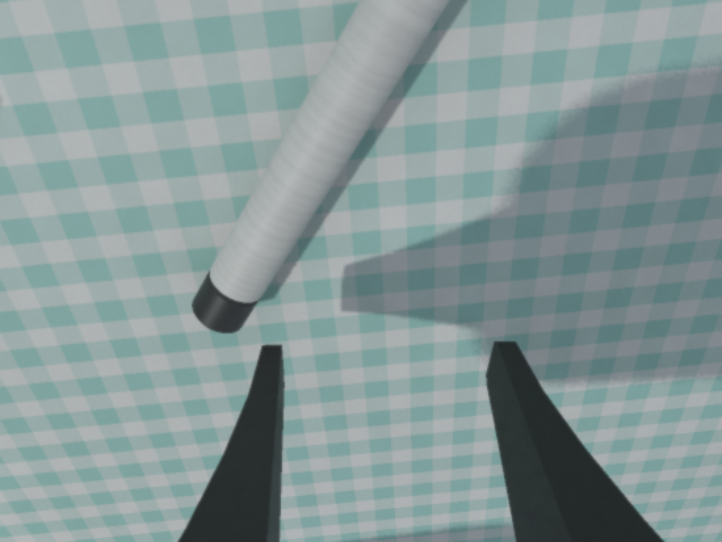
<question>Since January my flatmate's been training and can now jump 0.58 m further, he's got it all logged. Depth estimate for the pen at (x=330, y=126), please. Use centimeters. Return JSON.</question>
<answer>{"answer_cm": 9.2}</answer>
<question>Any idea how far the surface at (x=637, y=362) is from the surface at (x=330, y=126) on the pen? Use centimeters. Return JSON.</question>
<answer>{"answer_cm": 9.2}</answer>
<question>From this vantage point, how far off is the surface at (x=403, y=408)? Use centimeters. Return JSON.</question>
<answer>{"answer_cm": 14.7}</answer>
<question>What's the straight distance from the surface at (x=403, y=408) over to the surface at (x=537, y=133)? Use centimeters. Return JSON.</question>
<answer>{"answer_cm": 6.9}</answer>
